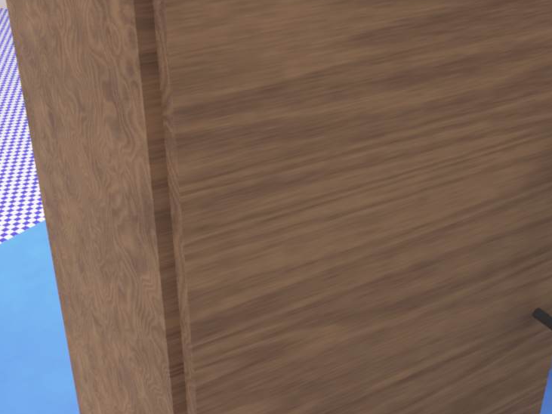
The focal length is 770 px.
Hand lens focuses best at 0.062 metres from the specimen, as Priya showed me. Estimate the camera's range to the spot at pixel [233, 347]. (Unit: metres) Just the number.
0.41

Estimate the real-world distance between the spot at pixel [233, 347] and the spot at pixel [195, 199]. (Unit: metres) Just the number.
0.097

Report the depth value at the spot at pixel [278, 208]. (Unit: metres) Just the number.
0.383

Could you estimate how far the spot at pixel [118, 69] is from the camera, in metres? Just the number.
0.357

